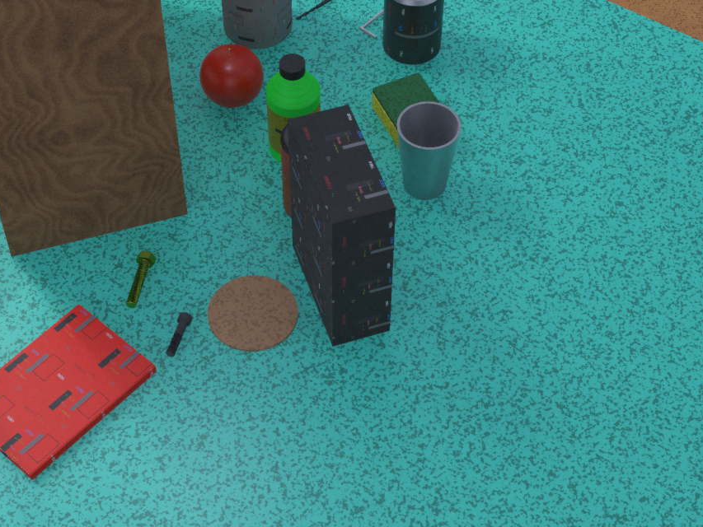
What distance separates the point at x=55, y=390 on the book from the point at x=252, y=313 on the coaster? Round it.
0.2m
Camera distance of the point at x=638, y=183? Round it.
1.8m
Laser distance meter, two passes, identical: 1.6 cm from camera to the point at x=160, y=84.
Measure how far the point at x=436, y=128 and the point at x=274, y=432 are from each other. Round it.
0.4m
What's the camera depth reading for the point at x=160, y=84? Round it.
That 1.6 cm doesn't fit this picture. I'd estimate 1.6m.
